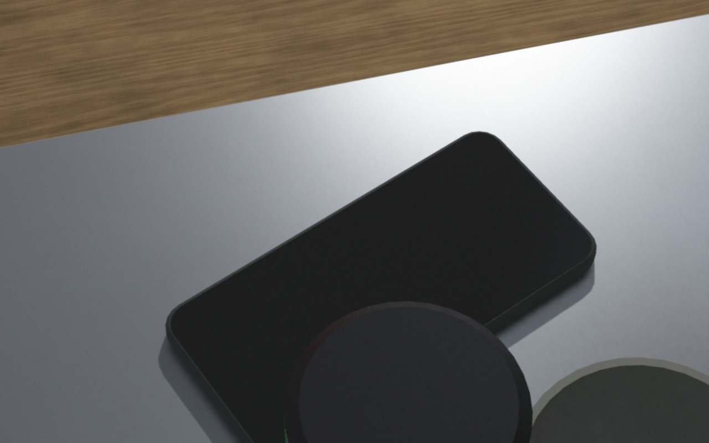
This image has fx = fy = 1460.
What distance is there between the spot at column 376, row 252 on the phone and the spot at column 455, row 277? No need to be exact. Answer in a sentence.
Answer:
The straight-line distance between the spot at column 376, row 252 on the phone and the spot at column 455, row 277 is 3 centimetres.
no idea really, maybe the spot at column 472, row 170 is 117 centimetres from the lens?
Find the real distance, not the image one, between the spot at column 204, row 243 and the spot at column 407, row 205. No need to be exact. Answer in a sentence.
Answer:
Taking depth into account, the spot at column 204, row 243 and the spot at column 407, row 205 are 8 centimetres apart.
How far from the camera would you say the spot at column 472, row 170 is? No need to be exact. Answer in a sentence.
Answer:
In camera coordinates, the spot at column 472, row 170 has a depth of 56 centimetres.
